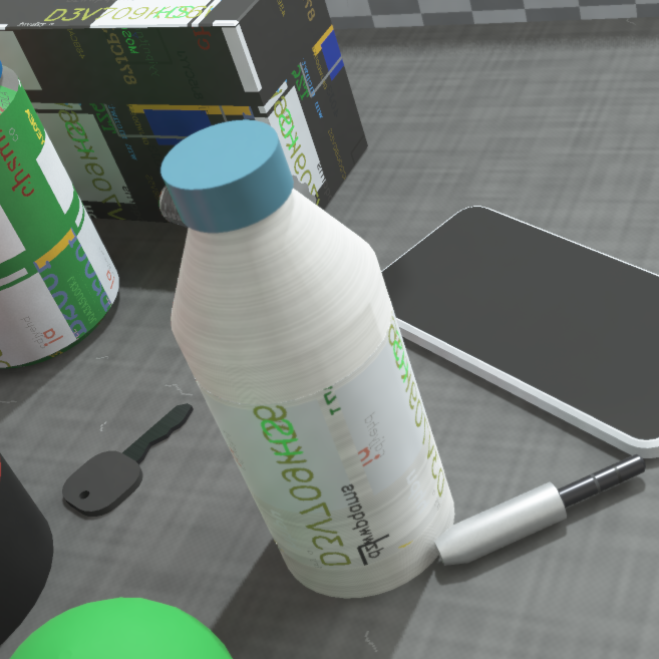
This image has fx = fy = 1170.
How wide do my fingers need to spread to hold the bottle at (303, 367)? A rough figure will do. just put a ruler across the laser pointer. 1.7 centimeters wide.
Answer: About 6 centimeters
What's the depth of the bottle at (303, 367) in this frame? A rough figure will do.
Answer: About 30 centimeters
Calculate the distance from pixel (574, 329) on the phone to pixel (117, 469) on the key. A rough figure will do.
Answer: About 17 centimeters
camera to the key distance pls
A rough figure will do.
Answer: About 42 centimeters
